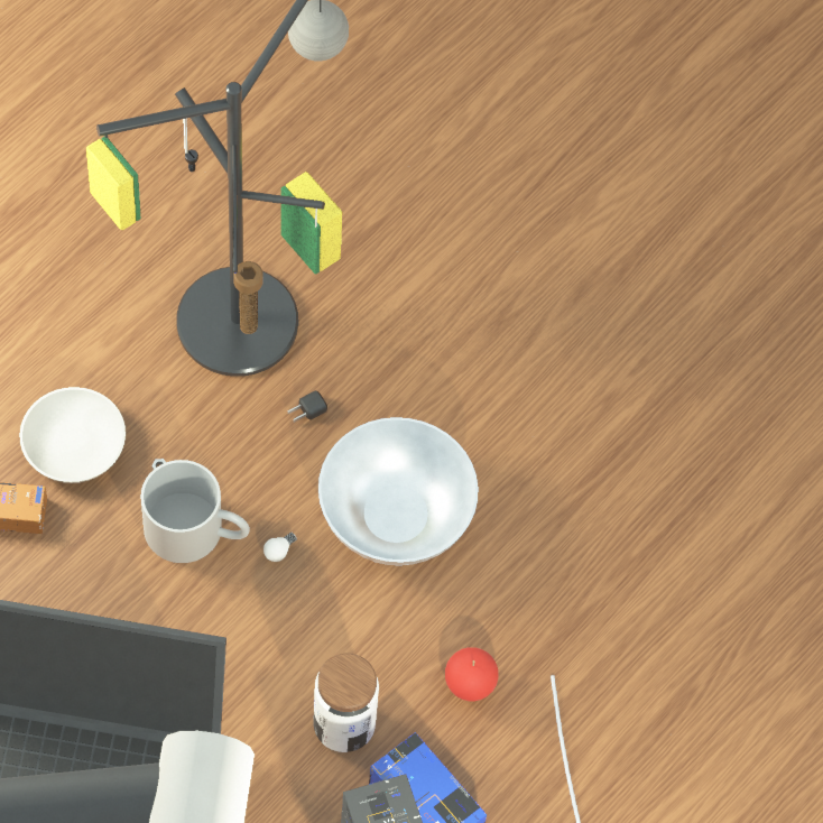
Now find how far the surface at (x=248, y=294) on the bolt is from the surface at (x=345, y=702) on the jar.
Approximately 0.45 m.
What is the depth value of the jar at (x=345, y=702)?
Approximately 3.13 m.
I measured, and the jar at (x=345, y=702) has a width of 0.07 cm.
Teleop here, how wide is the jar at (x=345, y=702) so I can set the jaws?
It looks closer to 0.07 m, so I'd double-check that 0.07 cm.
